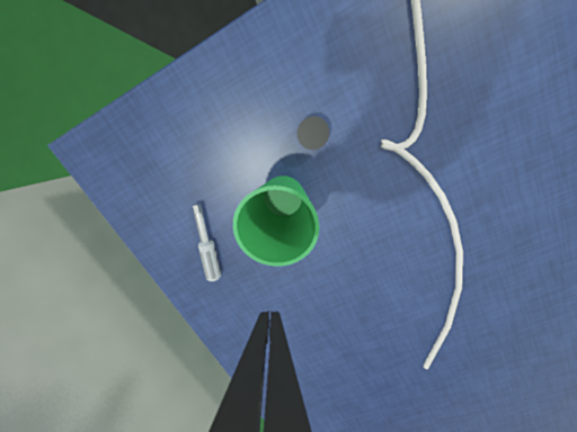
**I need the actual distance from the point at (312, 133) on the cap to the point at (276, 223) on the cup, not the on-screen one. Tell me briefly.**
Around 9.9 cm.

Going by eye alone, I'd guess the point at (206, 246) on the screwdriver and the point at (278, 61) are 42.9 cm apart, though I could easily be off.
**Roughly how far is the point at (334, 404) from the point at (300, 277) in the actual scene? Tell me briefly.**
About 23.5 cm, straight-line.

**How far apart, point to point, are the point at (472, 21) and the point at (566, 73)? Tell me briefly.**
The distance is about 10.3 cm.

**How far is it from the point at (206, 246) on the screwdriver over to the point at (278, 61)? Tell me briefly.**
Approximately 20.9 cm.

